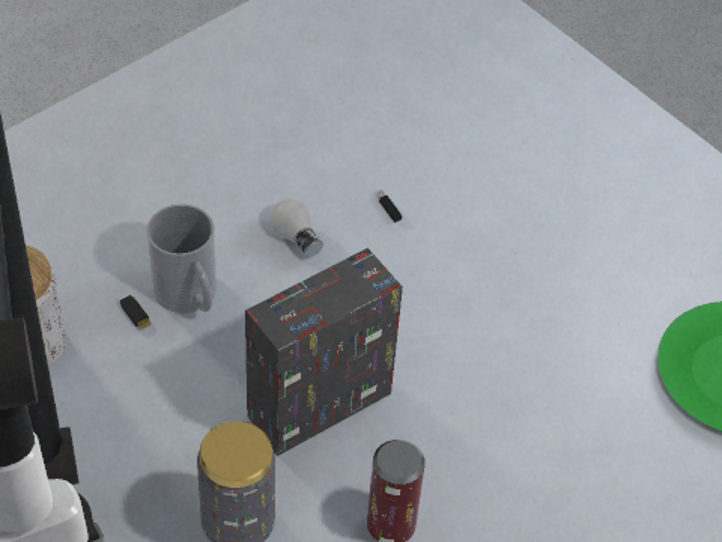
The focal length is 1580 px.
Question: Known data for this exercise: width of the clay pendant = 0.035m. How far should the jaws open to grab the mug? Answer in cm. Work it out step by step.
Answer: Depth: about 182.7 cm
Endpoints: (150, 260), (214, 257)
Span in pixels = sqrt((214 - 150)^2 + (260 - 257)^2) = 64 px
Real span = depth * span in pixels / focal length = 182.7 * 64 / 1580 = 7.4 cm
